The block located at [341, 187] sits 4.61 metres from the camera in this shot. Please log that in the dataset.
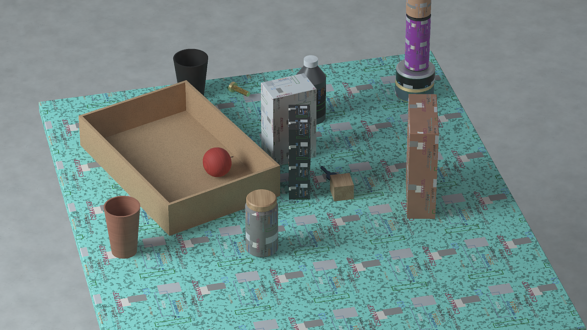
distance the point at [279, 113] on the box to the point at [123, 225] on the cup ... 0.45 metres
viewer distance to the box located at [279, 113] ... 4.66 metres
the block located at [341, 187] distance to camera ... 4.61 metres
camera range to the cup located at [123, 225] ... 4.41 metres
